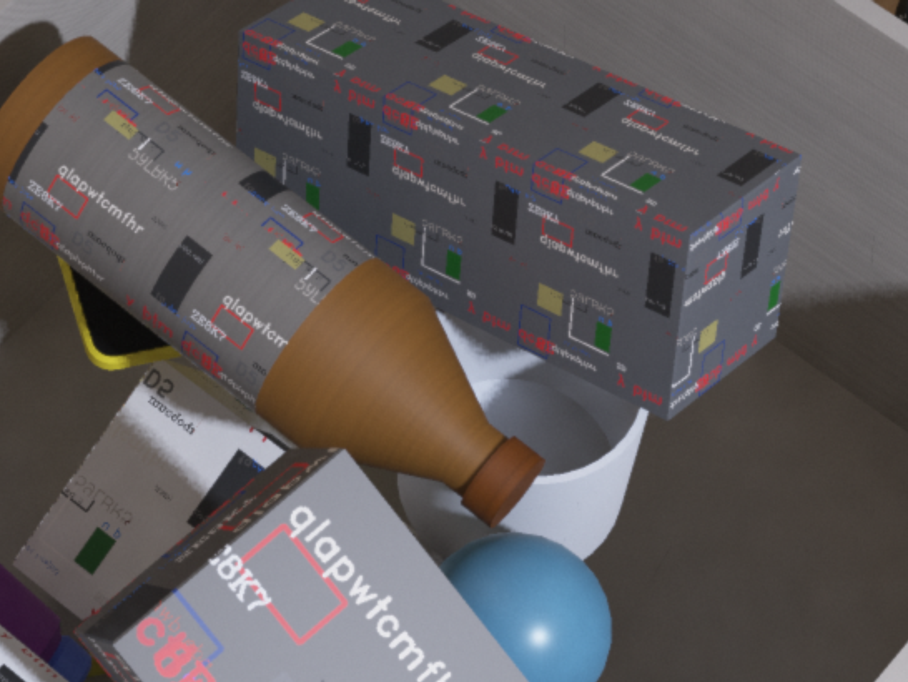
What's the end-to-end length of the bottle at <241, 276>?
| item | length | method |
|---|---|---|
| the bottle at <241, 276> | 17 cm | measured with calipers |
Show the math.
Real size: about 17.0 cm, as given
No estimate is needed, so the answer is 17.0 cm.
